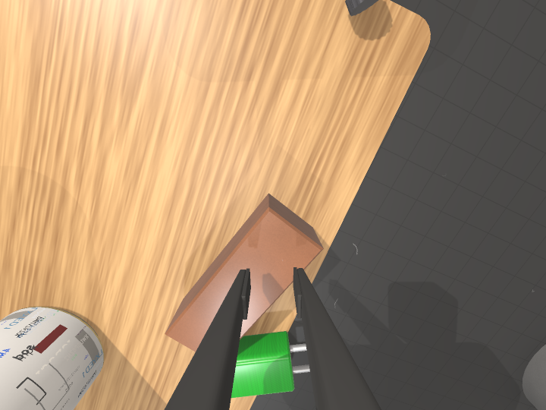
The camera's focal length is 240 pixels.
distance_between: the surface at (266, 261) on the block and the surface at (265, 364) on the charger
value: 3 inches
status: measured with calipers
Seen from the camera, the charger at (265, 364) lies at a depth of 6 inches.
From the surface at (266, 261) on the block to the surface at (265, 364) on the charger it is 3 inches.
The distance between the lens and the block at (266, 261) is 5 inches.
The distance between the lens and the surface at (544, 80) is 5 inches.
